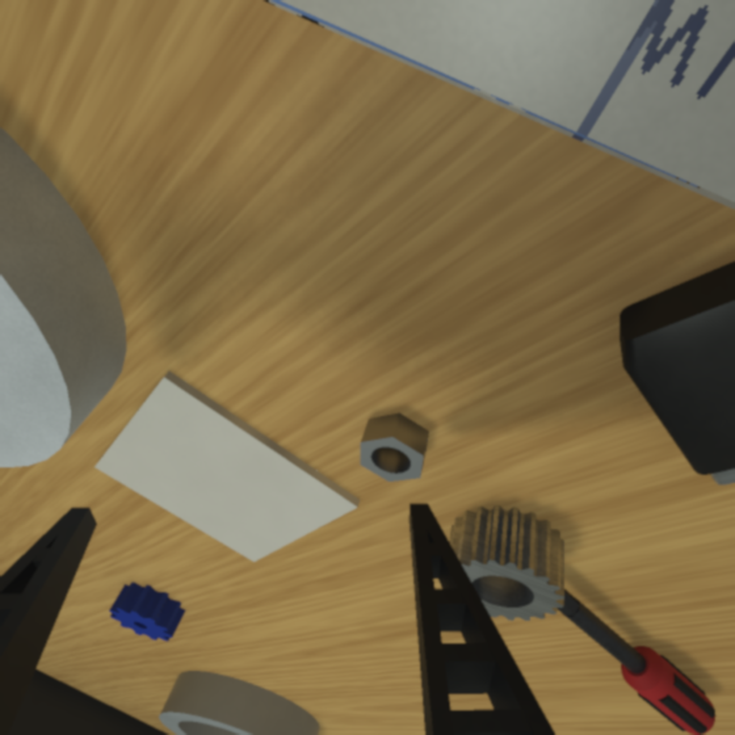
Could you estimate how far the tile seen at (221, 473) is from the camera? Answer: 175 mm.
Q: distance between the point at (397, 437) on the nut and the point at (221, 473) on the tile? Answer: 70 mm.
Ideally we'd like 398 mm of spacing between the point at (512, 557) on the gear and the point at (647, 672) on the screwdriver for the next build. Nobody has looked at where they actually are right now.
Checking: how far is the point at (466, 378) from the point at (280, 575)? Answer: 139 mm.
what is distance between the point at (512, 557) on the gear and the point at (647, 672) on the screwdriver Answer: 79 mm.
